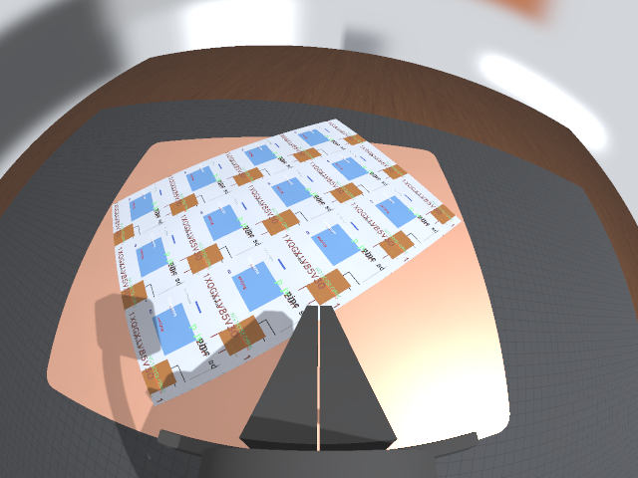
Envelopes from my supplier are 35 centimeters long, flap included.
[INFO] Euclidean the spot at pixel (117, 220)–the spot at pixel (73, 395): 17 centimeters.
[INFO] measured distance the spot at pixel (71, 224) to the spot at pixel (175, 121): 21.1 centimeters.
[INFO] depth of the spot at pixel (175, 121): 32.1 centimeters.
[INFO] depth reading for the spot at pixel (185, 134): 29.7 centimeters.
